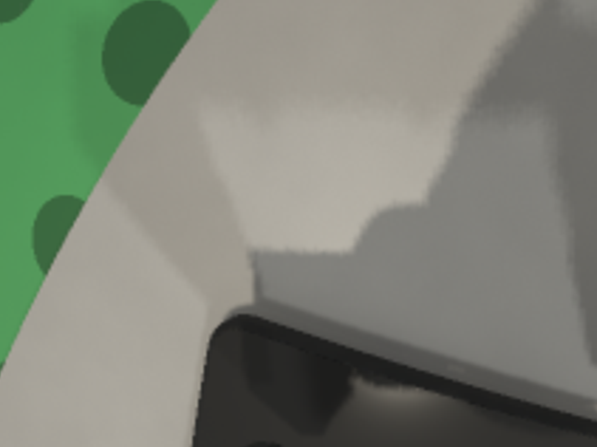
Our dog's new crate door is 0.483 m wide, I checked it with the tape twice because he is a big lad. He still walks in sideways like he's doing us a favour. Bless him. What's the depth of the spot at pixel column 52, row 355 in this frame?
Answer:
Somewhere near 0.195 m.
